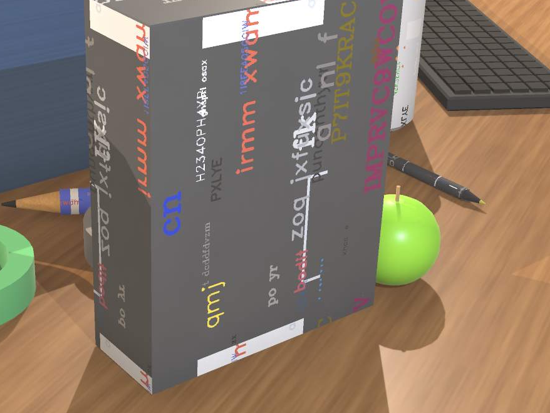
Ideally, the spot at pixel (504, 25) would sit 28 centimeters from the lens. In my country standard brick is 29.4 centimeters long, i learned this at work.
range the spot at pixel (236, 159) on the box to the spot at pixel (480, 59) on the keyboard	58.3 centimeters
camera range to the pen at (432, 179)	87.8 centimeters
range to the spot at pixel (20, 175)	84.7 centimeters
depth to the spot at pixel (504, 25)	128 centimeters
